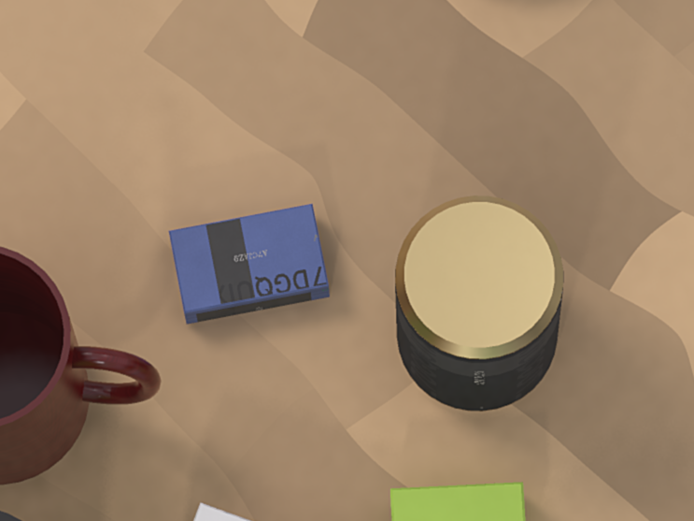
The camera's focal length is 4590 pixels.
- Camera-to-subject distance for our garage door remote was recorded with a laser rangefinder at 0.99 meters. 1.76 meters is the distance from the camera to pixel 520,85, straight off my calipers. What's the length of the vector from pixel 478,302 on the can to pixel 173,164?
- About 0.17 meters.
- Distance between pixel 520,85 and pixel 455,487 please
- About 0.17 meters.
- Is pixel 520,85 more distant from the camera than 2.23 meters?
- No.
